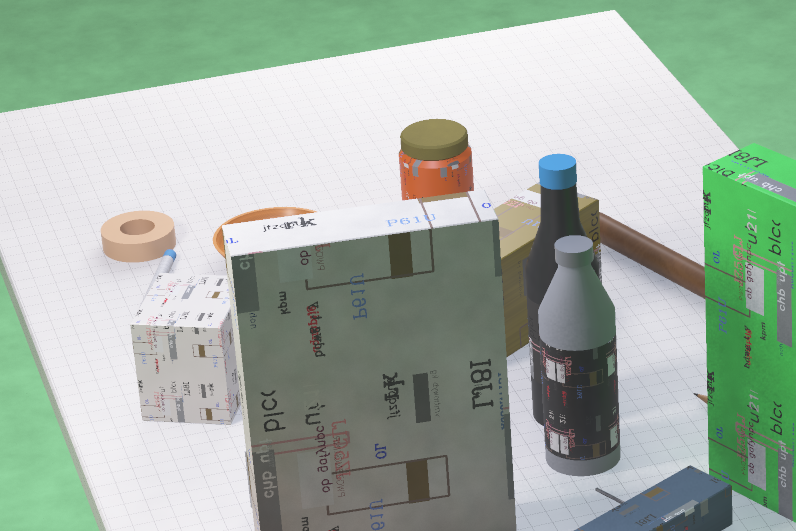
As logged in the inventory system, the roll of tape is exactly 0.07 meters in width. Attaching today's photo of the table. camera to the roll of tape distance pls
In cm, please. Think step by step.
Physical size ≈ 7.0 cm (from the question)
Endpoints: (101, 237), (175, 237)
Apparent size = 175 - 101 = 74 px
Focal length ≈ 3130 px
Distance = focal length × physical size / apparent size = 3130 × 7.0 / 74 = 296.1 cm
